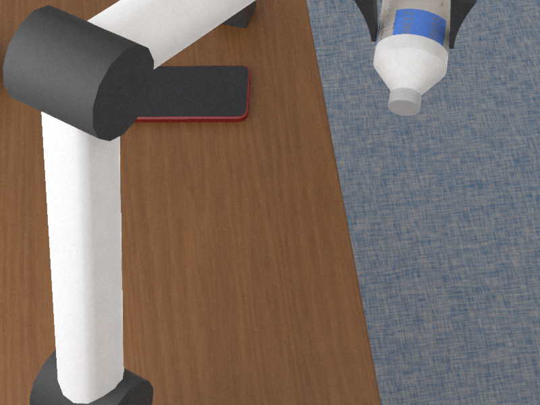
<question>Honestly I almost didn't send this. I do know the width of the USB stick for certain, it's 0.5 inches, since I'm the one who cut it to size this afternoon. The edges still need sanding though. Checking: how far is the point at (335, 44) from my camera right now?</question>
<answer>104.5 inches</answer>
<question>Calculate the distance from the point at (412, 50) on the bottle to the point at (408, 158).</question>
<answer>42.3 inches</answer>
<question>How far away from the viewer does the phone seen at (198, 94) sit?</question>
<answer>61.2 inches</answer>
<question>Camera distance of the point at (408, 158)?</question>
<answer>97.8 inches</answer>
